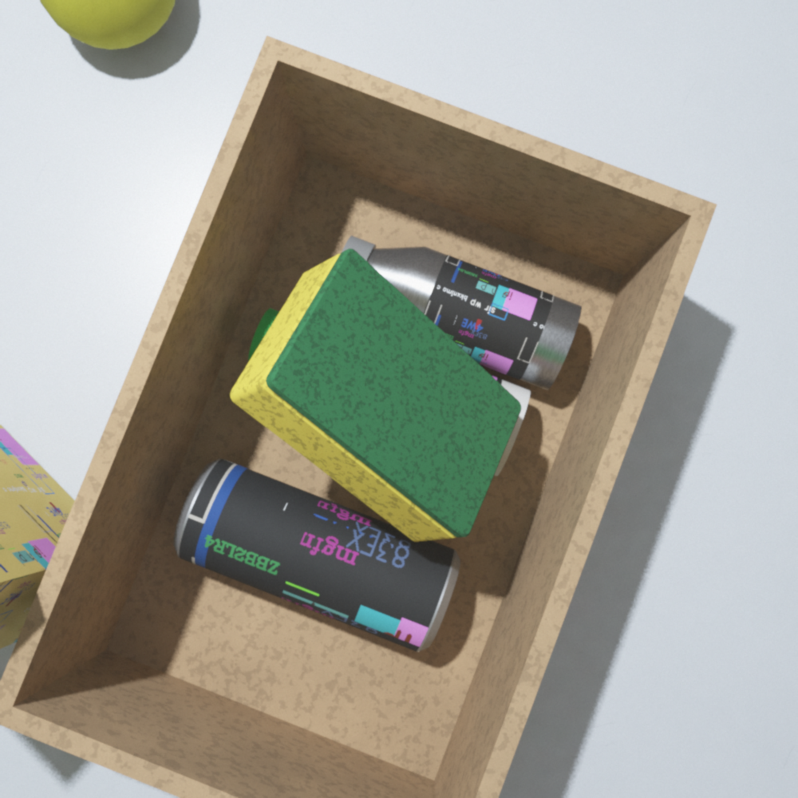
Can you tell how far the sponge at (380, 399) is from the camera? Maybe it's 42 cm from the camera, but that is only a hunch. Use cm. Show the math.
Real size ≈ 7.8 cm
Edge pixels: (330, 476), (442, 330)
Apparent size = √((442 - 330)² + (476 - 330)²) = 184 px
Focal length ≈ 930 px
Depth = focal length · real size / apparent size = 930 · 7.8 / 184 = 39.4 cm
